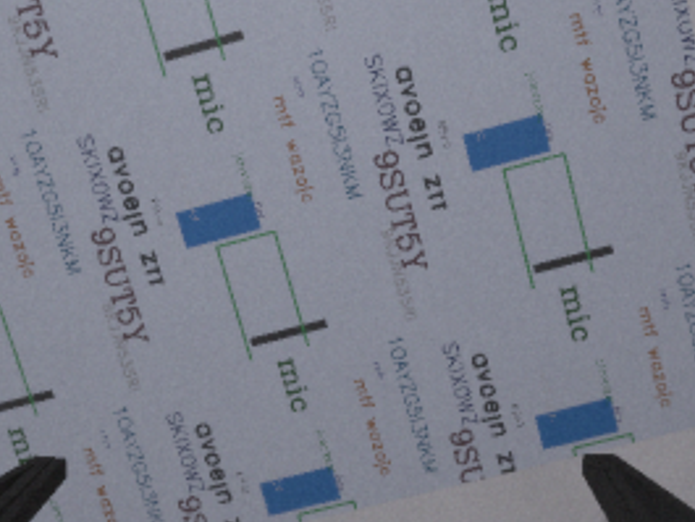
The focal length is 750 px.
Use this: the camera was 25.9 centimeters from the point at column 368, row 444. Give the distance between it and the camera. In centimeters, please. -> 25.9 centimeters
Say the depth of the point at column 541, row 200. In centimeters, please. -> 23.9 centimeters
